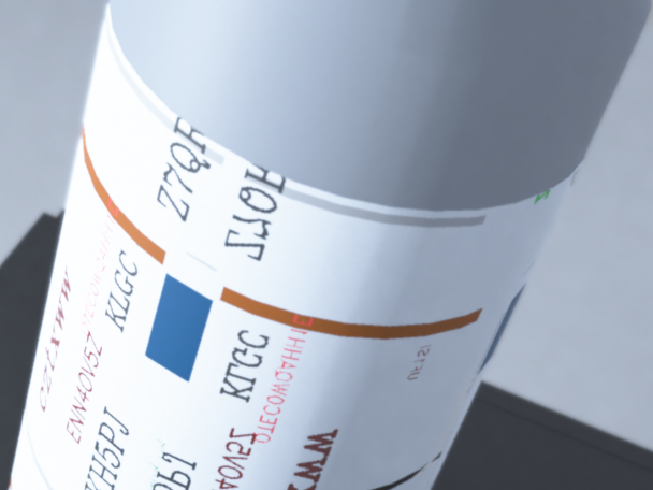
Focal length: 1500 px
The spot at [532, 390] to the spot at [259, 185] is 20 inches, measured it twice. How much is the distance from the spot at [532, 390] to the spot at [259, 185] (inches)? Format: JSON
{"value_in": 20}
